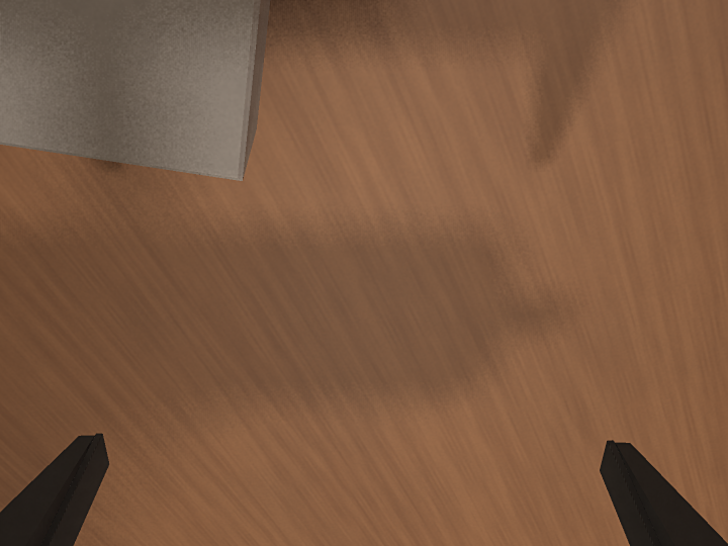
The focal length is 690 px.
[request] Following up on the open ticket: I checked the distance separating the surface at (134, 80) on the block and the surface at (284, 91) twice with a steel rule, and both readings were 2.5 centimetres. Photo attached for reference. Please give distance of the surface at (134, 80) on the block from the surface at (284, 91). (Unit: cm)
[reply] 2.5
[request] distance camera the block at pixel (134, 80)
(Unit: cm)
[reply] 7.6
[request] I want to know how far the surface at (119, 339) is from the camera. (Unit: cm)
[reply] 11.8
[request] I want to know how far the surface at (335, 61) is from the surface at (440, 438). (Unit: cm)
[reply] 7.5
